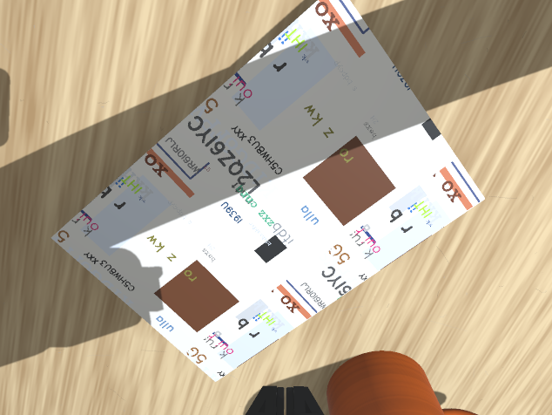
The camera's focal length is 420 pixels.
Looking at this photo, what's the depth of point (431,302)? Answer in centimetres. ~26.7 cm
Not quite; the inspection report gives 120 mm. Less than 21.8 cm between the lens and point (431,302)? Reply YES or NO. YES
